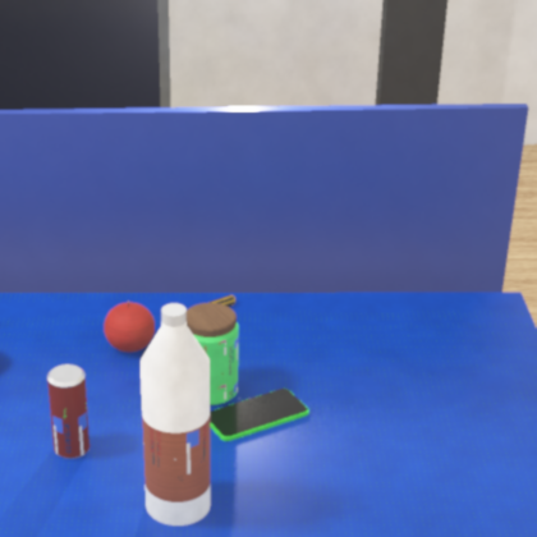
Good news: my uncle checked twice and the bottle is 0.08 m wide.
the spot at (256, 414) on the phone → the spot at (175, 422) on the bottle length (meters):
0.29
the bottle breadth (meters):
0.08
